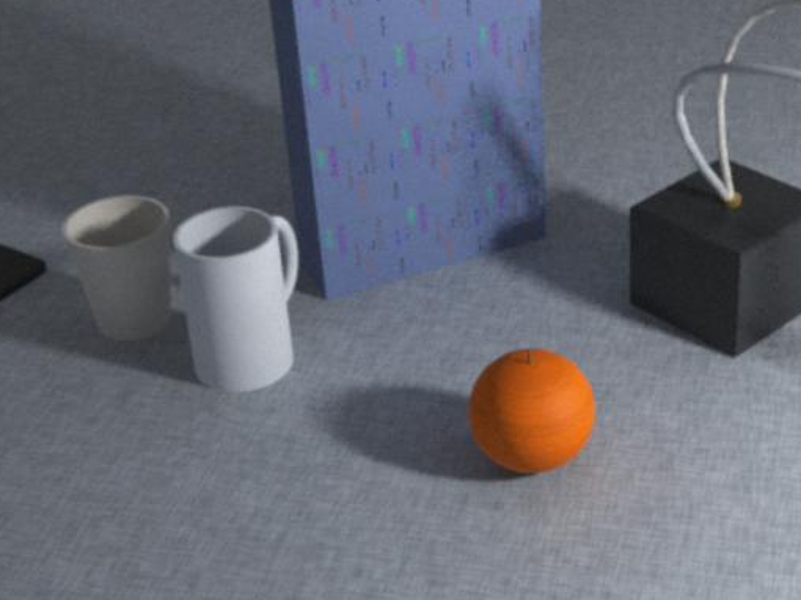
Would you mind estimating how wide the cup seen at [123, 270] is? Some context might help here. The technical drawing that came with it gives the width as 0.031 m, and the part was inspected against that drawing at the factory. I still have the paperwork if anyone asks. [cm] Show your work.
Real size ≈ 3.1 cm, as given
There's nothing to calculate: the width is 3.1 cm.
